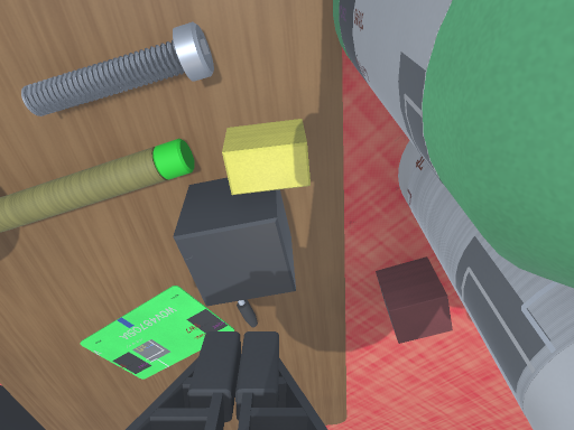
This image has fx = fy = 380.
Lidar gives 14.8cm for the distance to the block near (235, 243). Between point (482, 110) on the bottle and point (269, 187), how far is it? Straight line: 11.2cm.
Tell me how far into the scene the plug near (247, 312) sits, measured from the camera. That's 22.3cm.
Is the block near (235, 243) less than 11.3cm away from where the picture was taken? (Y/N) N
